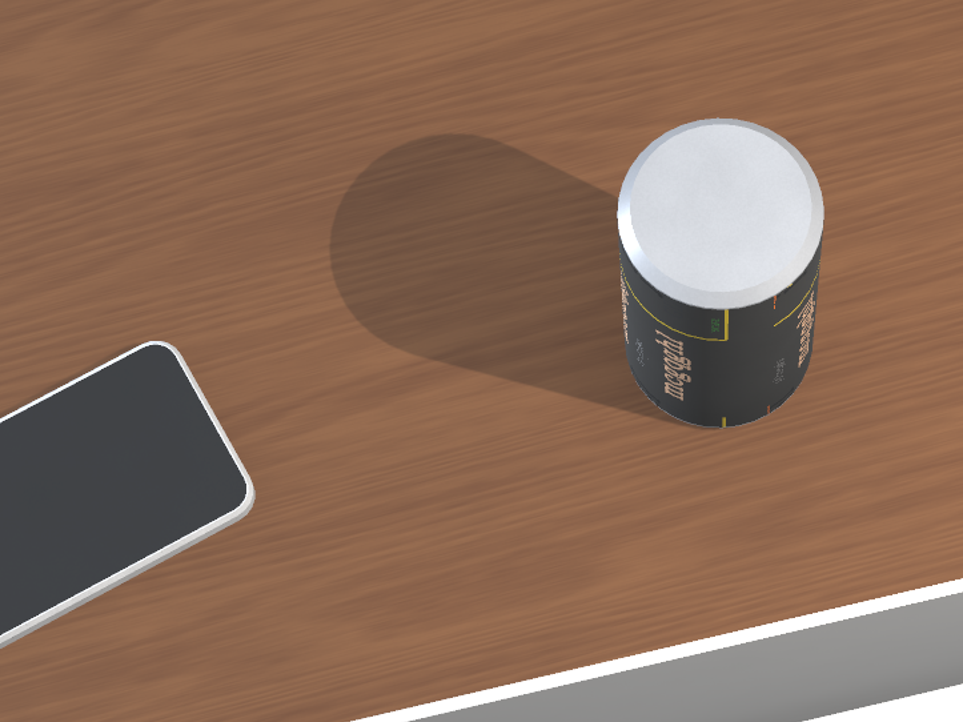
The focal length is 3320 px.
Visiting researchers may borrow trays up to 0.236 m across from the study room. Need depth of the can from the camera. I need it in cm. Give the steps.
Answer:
Physical size ≈ 6.3 cm
Endpoints: (621, 273), (818, 273)
Size in the image = 818 − 621 = 197 px
Depth = focal length × physical size / size in the image = 3320 × 6.3 / 197 = 106.2 cm
